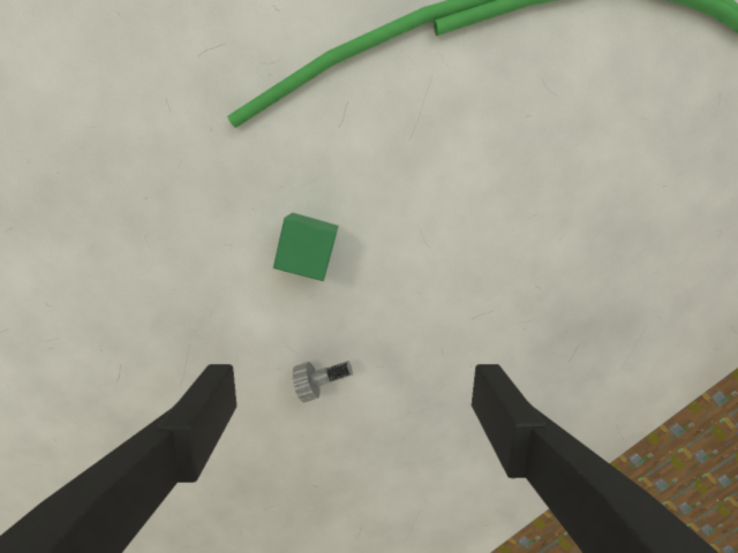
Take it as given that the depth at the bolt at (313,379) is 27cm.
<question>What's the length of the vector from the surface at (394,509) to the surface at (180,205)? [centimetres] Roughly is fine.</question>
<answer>34cm</answer>
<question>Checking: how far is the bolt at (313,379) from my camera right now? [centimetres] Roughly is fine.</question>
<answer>27cm</answer>
